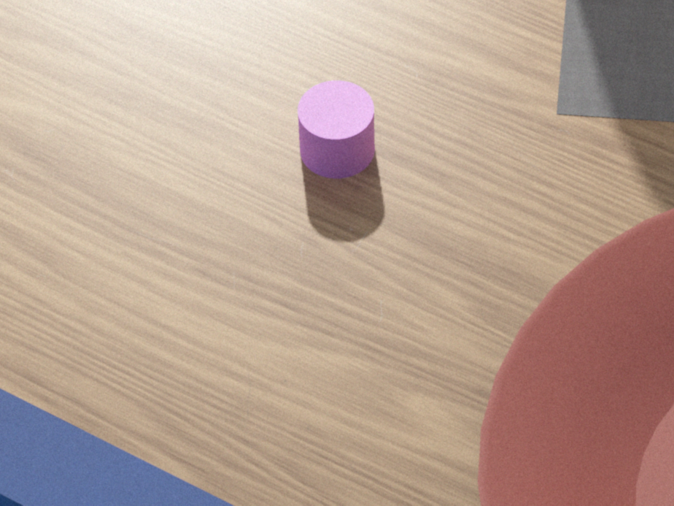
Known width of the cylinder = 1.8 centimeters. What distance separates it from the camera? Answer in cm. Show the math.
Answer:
Physical size ≈ 1.8 cm (your figure)
Endpoints: (299, 130), (374, 128)
Size in pixels = √((374 − 299)² + (130 − 128)²) = 75 px
Focal length ≈ 3220 px
Depth = focal length × physical size ÷ size in pixels = 3220 × 1.8 ÷ 75 = 77.3 cm
